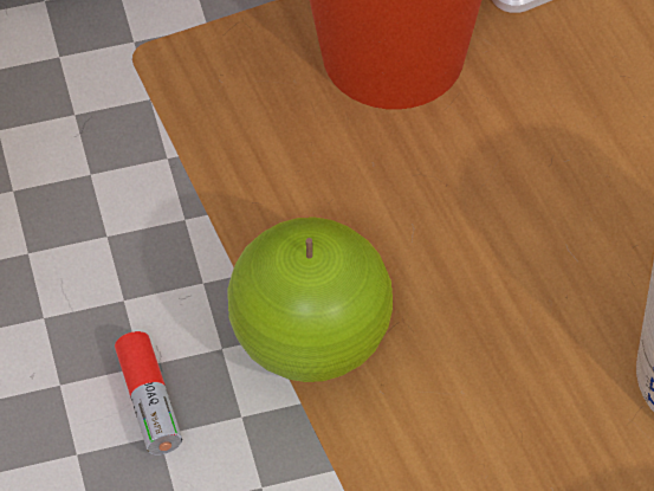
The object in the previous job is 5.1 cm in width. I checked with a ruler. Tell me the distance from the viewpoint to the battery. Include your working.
Physical size ≈ 1.3 cm
Endpoints: (131, 398), (164, 387)
Apparent size = √((164 - 131)² + (398 - 387)²) = 35 px
Focal length ≈ 2610 px
Distance from the camera = focal length × physical size / apparent size = 2610 × 1.3 / 35 = 96.9 cm
